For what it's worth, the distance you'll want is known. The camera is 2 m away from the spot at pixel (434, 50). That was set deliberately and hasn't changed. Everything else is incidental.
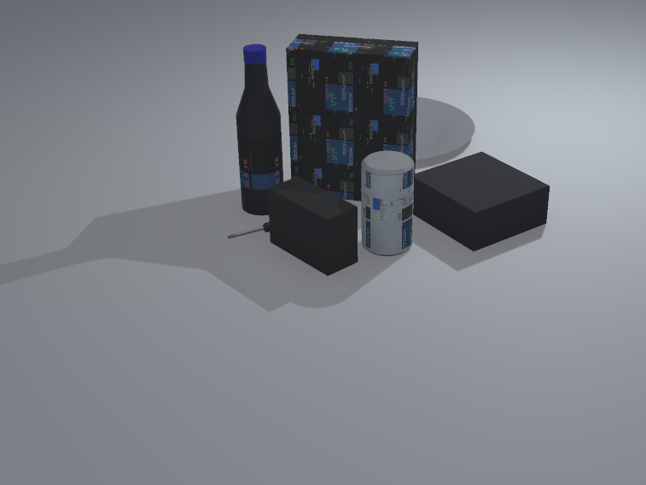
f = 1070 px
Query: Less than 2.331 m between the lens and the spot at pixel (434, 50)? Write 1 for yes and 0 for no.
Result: 1
